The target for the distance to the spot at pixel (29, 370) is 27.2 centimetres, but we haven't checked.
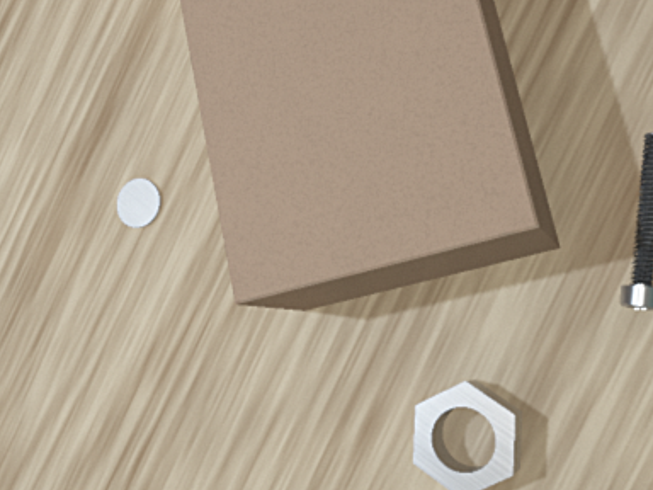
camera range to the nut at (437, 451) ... 29.6 centimetres.
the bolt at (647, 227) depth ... 28.4 centimetres.
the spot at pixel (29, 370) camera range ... 37 centimetres.
